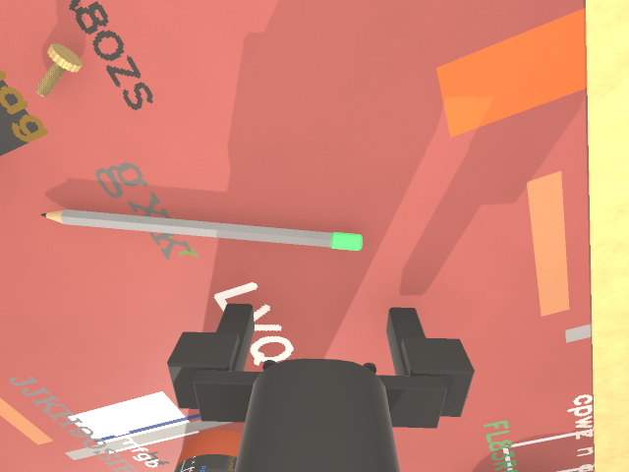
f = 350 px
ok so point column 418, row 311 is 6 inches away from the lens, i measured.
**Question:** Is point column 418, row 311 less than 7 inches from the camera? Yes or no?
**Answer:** Yes

